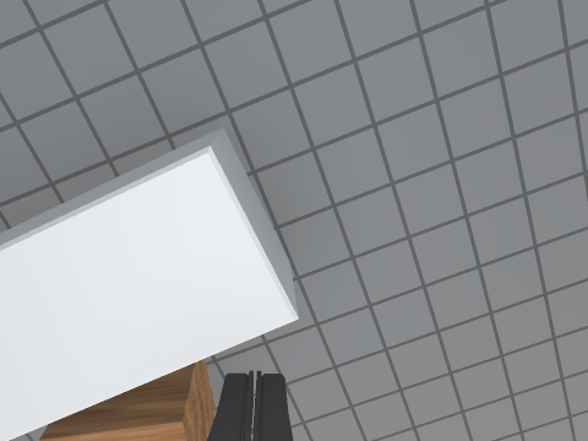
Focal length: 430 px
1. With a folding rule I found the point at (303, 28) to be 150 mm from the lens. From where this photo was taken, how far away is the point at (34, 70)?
147 mm
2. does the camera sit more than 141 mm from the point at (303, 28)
Yes
